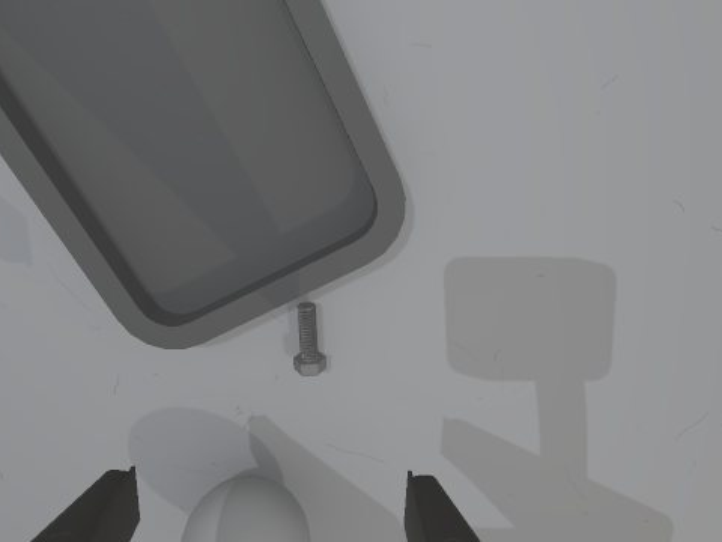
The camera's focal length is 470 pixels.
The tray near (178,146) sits 13.2 cm from the camera.
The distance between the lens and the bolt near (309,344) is 15.1 cm.
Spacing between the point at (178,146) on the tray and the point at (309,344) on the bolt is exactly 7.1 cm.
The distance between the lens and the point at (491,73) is 13.6 cm.
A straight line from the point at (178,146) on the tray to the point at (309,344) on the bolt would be 7.1 cm long.
